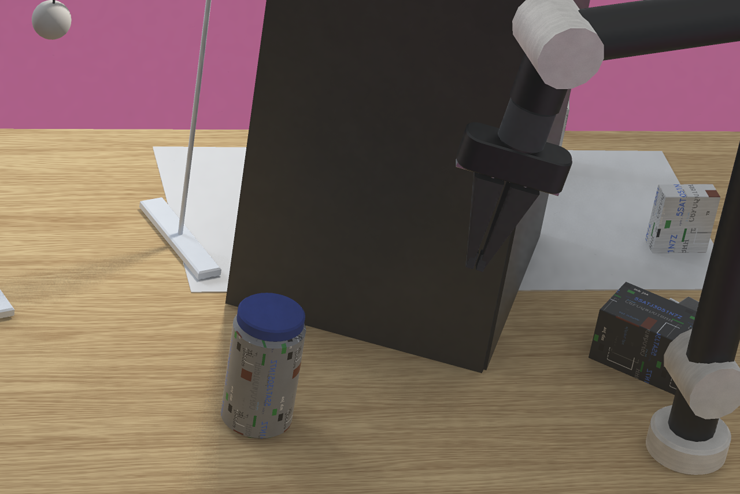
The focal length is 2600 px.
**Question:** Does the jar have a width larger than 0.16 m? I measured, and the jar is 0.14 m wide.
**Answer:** No

